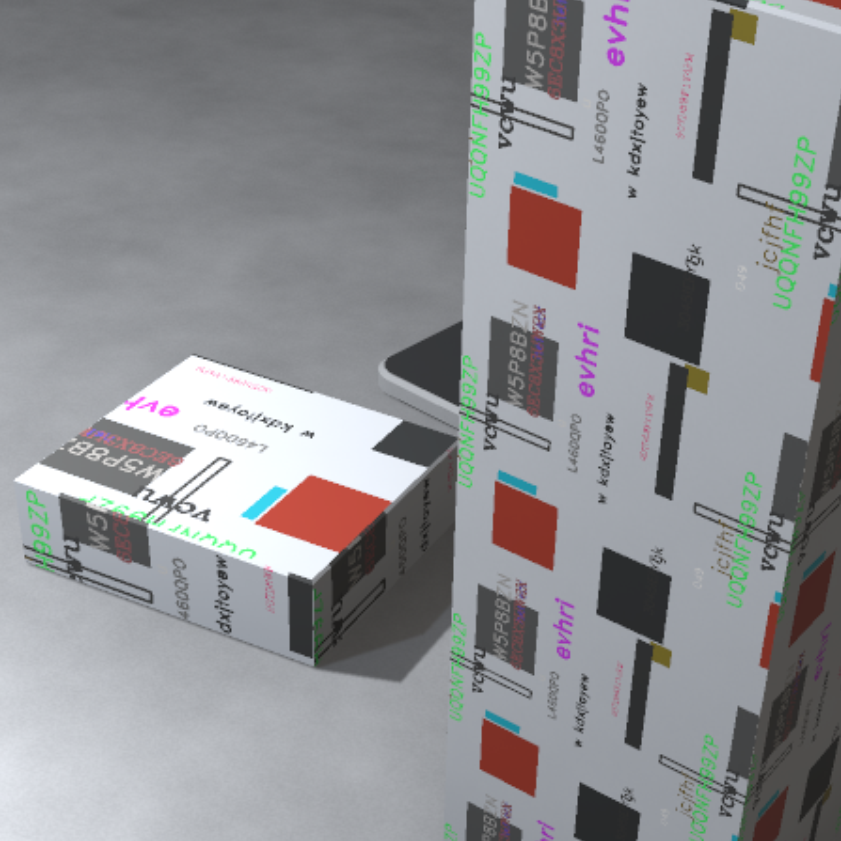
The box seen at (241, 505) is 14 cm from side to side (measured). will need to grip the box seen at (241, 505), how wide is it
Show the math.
Real size = 14.0 cm (given)
Answer: 14.0 cm
